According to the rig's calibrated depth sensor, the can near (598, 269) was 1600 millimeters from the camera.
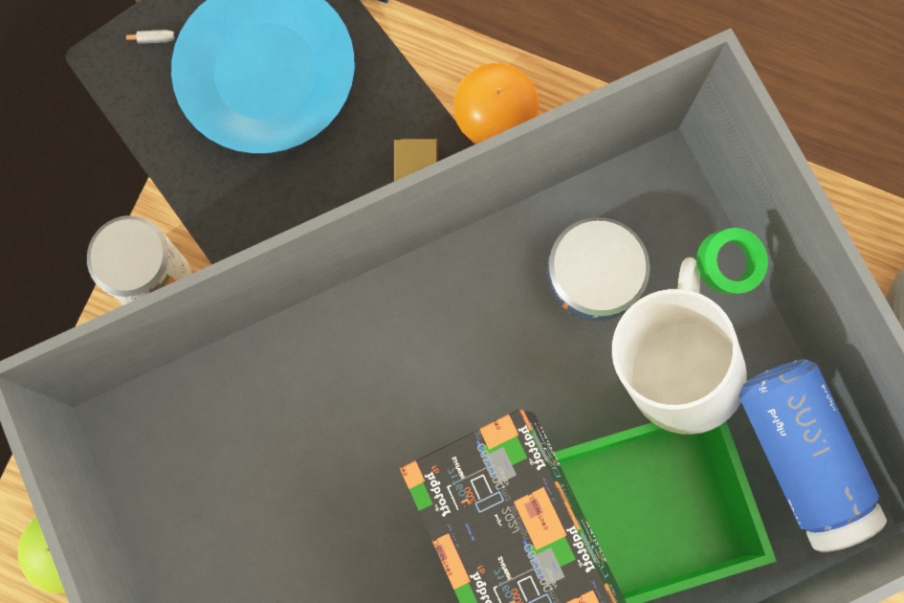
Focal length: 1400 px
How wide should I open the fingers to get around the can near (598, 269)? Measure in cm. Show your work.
Depth ≈ 160.0 cm (your figure)
Edges: (547, 268), (649, 268)
Size in the image = 649 − 547 = 102 px
Real size = depth × size in the image / focal length = 160.0 × 102 / 1400 = 11.7 cm
